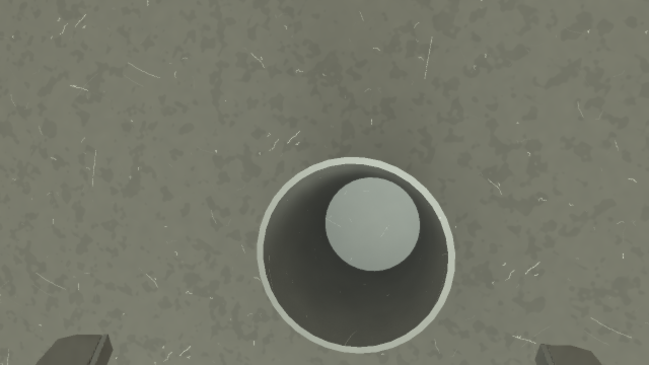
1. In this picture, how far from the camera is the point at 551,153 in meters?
0.313 m
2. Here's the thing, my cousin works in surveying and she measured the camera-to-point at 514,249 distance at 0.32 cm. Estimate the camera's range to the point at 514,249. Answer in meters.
I think there's been a mix-up: it looks like 0.322 m, not 0.32 cm.
